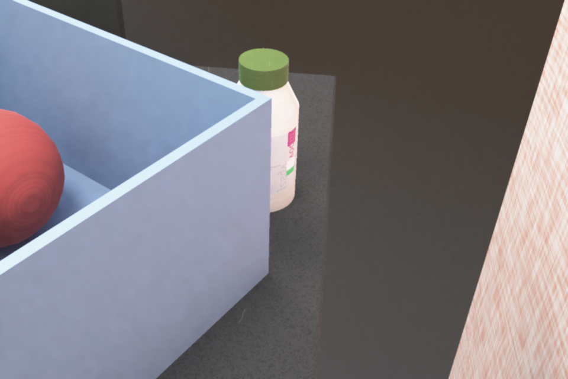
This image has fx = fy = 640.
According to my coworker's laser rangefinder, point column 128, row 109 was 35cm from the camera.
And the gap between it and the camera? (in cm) 35cm
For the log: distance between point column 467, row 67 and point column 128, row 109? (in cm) 178cm
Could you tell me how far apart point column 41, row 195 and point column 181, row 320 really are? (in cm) 11cm
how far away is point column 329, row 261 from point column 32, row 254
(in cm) 110cm
